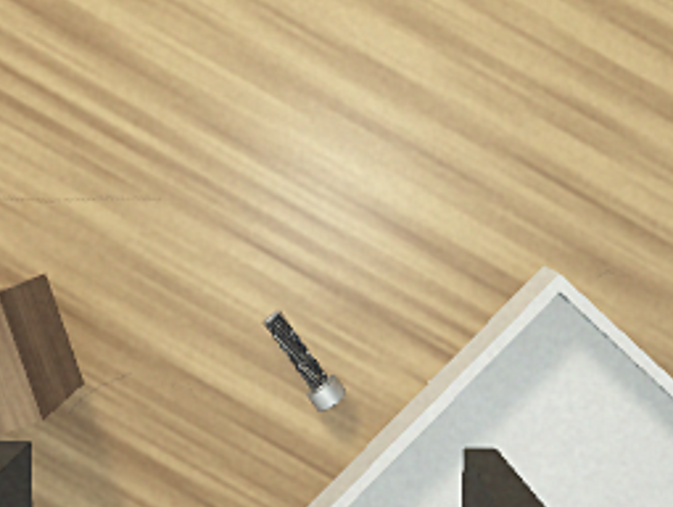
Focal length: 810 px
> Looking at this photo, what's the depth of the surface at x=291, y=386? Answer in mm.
219 millimeters
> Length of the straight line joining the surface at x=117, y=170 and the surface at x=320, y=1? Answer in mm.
69 millimeters
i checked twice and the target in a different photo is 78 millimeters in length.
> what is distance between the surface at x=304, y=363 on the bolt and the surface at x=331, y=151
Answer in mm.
55 millimeters
